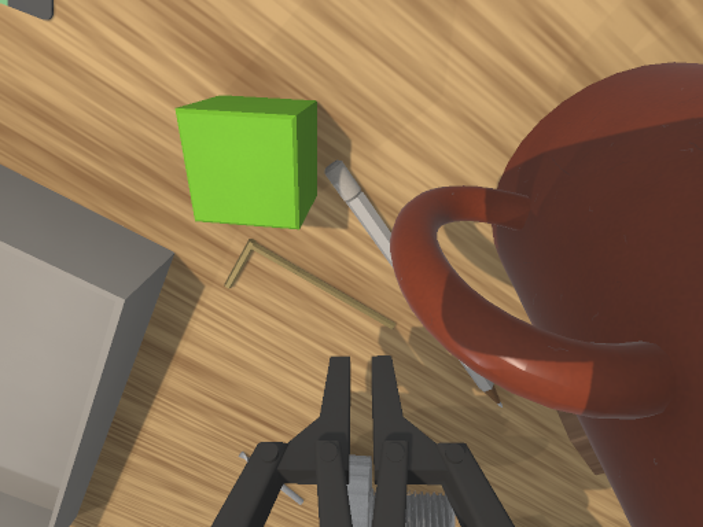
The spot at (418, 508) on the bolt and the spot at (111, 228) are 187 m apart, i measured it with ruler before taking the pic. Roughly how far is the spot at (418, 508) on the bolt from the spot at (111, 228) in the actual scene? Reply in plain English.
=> That 187 m doesn't fit this picture. I'd estimate 187 mm.
